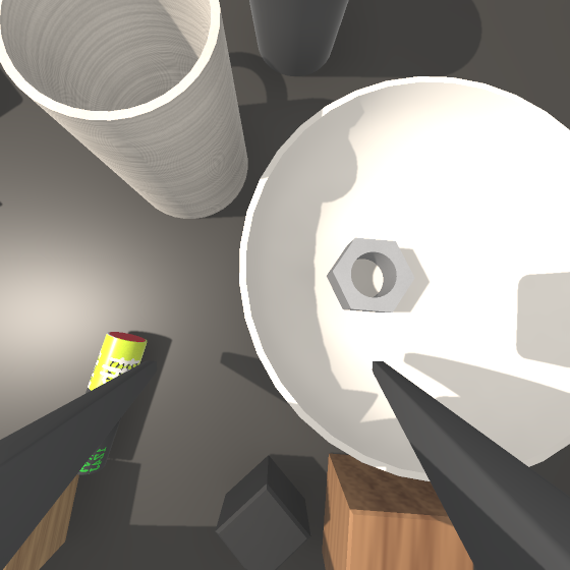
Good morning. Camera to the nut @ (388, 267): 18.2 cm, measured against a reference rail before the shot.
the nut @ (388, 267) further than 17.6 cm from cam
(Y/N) Y
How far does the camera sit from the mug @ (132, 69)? 16.2 cm
